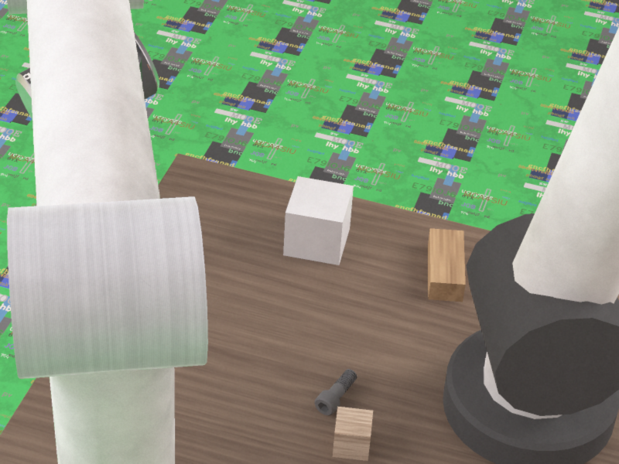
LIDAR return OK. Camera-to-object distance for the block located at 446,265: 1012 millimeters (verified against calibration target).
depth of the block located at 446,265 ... 1012 millimeters
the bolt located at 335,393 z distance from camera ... 931 millimeters
